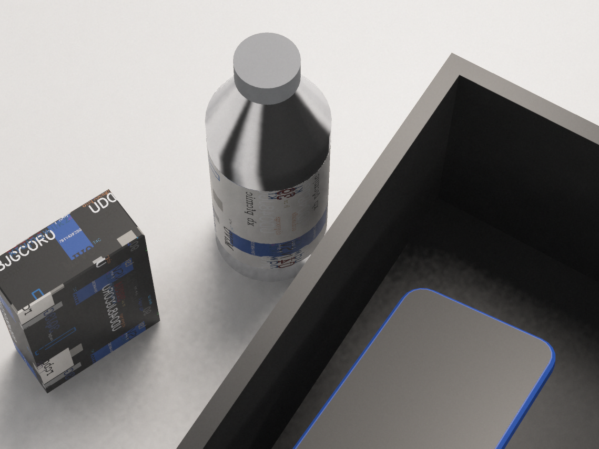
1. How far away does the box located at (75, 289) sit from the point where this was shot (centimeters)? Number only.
68.9
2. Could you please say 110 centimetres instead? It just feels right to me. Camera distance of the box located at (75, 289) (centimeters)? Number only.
68.9
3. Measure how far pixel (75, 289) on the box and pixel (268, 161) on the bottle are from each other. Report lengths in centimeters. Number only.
10.7
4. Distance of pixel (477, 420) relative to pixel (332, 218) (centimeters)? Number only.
19
